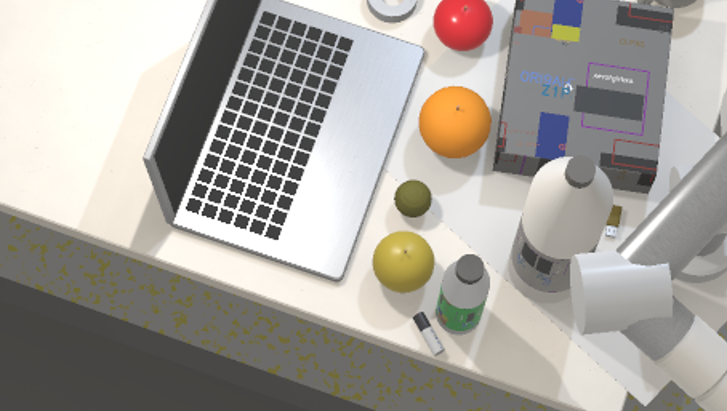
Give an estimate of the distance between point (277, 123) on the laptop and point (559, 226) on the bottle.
1.4 ft
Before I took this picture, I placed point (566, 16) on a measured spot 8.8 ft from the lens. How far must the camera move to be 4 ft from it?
4.8 ft
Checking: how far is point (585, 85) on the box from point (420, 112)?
0.6 ft
